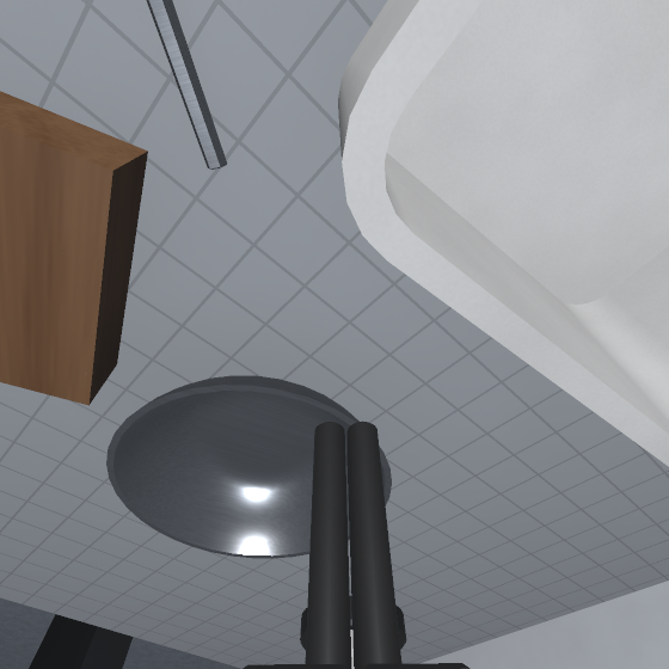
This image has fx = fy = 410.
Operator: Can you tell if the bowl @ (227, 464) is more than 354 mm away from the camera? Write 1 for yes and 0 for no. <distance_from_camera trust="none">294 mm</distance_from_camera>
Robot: 0
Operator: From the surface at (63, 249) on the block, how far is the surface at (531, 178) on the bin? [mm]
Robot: 158 mm
